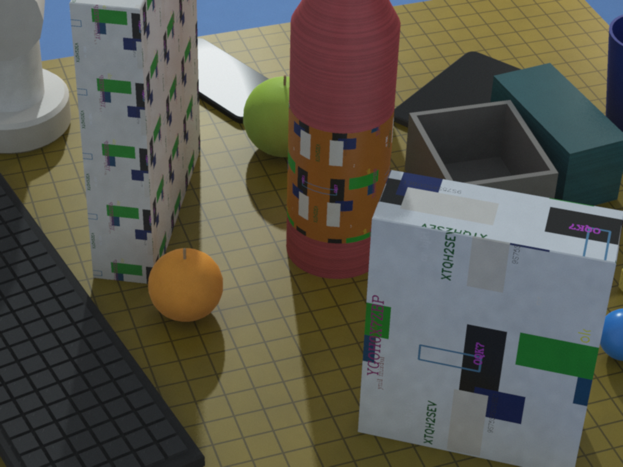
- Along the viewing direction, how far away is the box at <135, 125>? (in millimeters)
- 1175 millimetres.
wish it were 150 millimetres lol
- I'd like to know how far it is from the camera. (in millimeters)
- 1175 millimetres.
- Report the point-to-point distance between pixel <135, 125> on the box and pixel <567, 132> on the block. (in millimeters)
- 414 millimetres.
